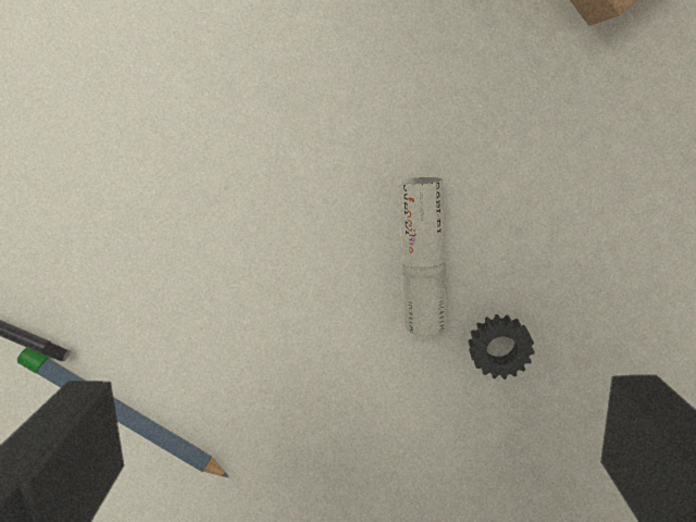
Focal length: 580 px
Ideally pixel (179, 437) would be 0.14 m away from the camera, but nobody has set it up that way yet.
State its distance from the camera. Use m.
0.291 m

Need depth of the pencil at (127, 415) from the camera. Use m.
0.284 m

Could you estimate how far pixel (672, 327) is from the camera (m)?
0.258 m

